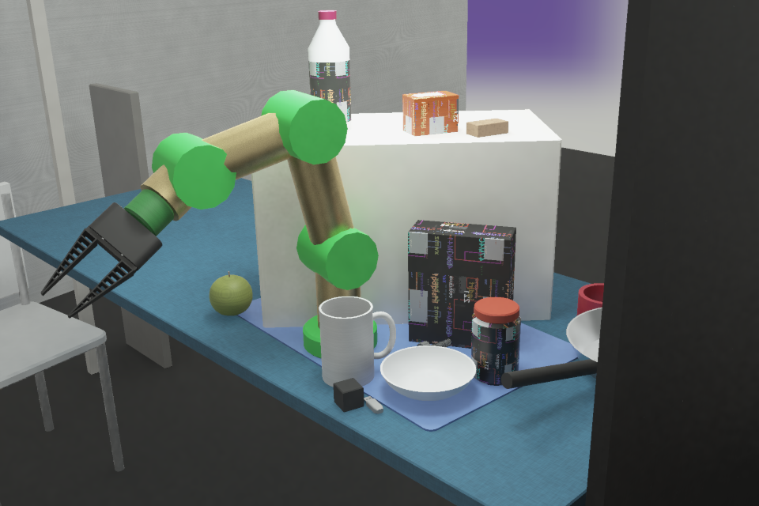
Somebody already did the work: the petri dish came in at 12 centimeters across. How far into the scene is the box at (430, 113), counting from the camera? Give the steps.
True size ≈ 9.2 cm
Edge pixels: (402, 113), (458, 113)
Apparent size = 458 − 402 = 56 px
Focal length ≈ 800 px
Depth = focal length × true size ÷ apparent size = 800 × 9.2 ÷ 56 = 131.4 cm
